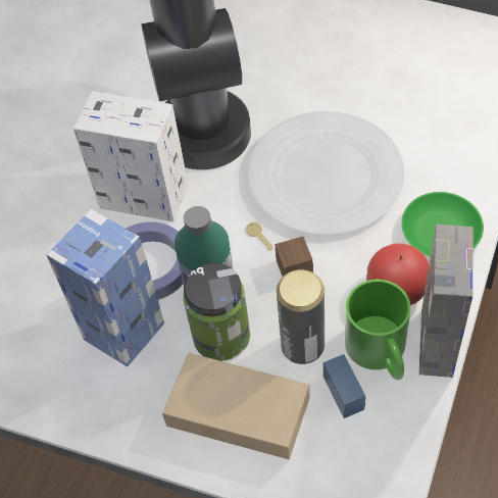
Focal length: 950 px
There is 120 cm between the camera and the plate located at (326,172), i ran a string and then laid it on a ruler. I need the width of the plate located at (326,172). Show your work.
Depth ≈ 120.0 cm (as stated)
Opposite edges: (248, 172), (403, 172)
Apparent size = 403 - 248 = 155 px
Real size = depth × apparent size / focal length = 120.0 × 155 / 950 = 19.6 cm
